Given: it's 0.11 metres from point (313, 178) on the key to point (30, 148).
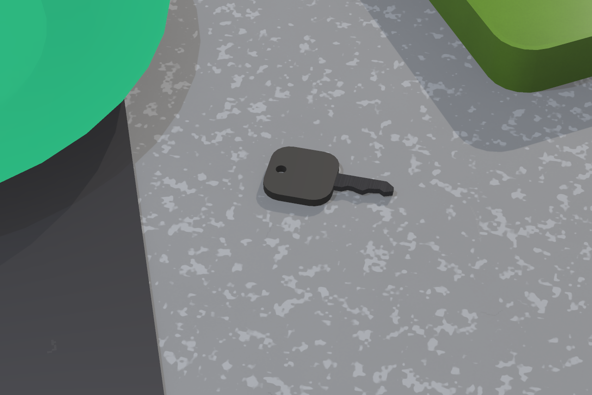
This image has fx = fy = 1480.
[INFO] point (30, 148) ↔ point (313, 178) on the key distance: 0.11 metres
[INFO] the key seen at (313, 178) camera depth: 0.58 metres
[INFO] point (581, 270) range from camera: 0.552 metres
